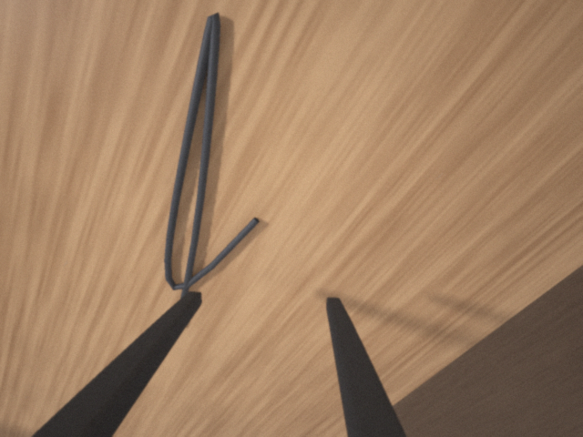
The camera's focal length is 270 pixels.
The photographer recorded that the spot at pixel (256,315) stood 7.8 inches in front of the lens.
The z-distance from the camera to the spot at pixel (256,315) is 7.8 inches.
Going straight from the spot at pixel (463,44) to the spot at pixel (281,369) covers 9.9 inches.
